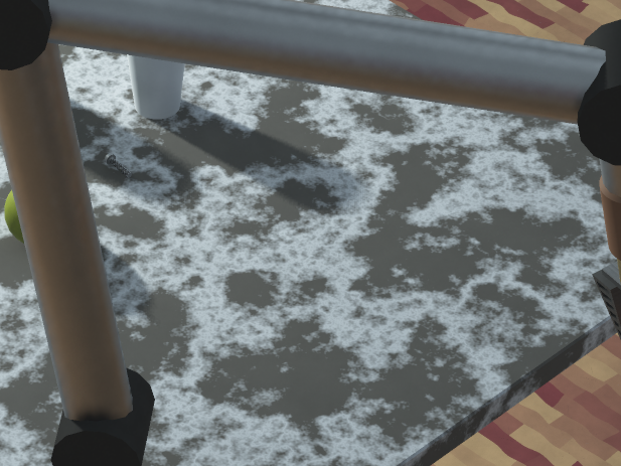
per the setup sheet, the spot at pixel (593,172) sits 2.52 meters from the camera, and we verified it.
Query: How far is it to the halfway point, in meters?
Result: 1.26
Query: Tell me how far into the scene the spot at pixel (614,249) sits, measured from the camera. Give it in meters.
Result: 1.78
